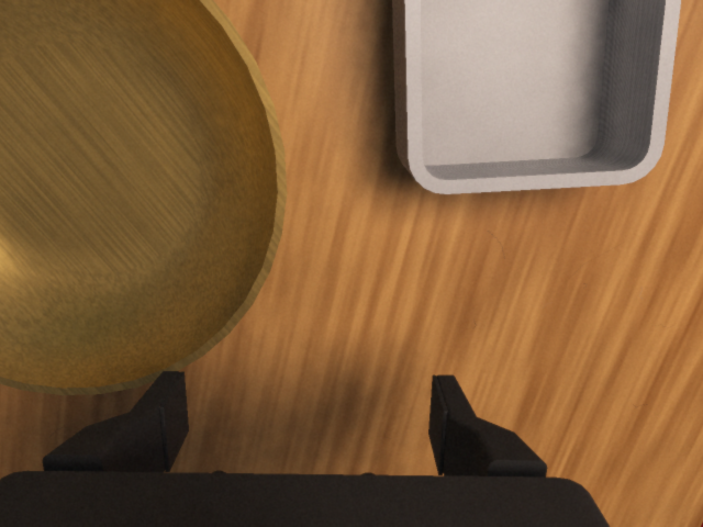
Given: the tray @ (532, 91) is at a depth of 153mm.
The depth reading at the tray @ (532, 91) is 153mm.
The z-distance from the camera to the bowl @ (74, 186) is 158mm.
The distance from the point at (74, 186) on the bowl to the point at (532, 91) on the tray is 133mm.
